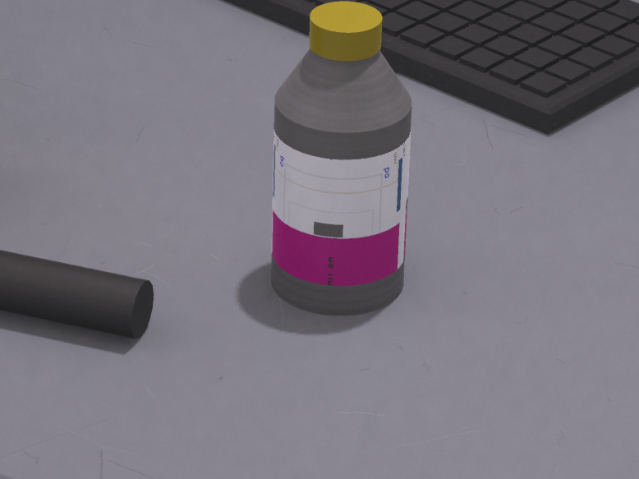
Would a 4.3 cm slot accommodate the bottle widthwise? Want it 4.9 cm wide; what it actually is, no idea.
Nope

